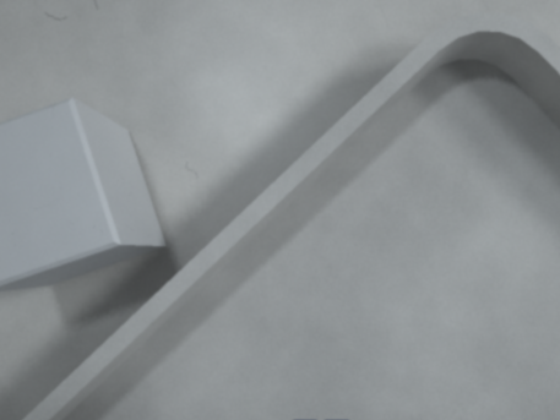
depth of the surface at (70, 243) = 6.9 in
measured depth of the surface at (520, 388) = 7.9 in
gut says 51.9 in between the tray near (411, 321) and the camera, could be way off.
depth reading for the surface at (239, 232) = 7.5 in
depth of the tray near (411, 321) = 8.2 in
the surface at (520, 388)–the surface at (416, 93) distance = 4.8 in
